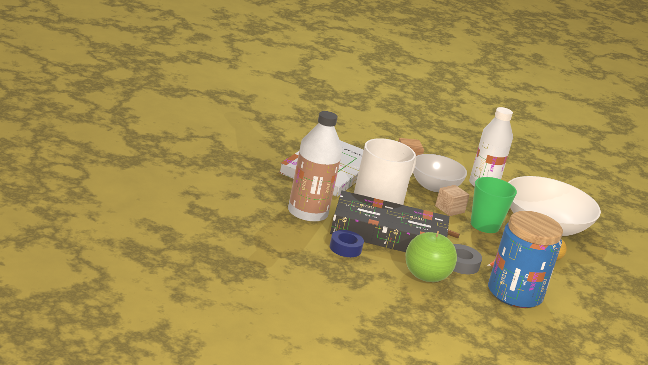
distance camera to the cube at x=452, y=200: 6.8ft
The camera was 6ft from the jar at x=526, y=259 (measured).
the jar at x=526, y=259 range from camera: 6ft
